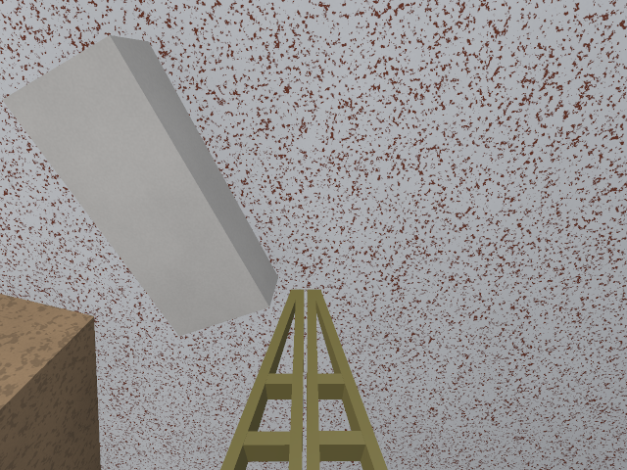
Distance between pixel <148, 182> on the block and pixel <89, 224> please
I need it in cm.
Somewhere around 5.4cm.
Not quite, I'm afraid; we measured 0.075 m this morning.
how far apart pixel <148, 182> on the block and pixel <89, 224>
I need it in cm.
7.5cm
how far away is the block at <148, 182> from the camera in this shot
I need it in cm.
It's 15.5cm away.
